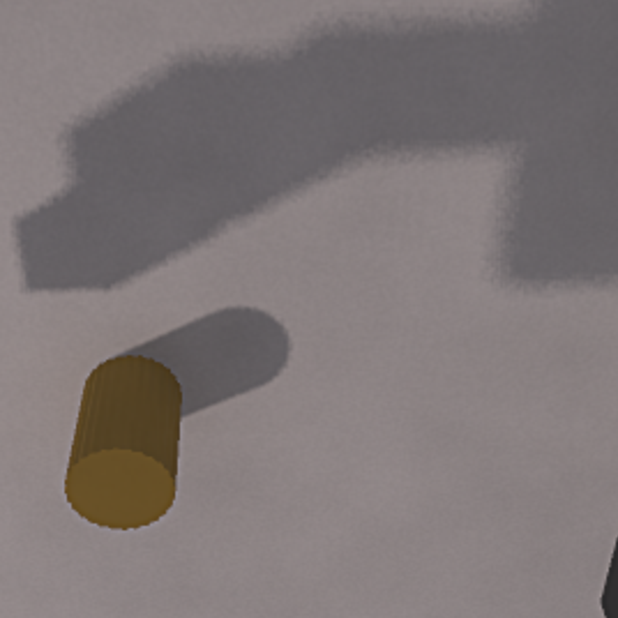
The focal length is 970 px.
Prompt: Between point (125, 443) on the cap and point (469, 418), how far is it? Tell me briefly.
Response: Roughly 6.1 cm in a straight line.

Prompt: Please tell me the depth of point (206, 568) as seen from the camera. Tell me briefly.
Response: Roughly 18.2 cm.

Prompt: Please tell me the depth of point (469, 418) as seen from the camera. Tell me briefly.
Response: 16.6 cm from the camera.

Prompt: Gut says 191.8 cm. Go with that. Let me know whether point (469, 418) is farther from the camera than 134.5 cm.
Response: No.

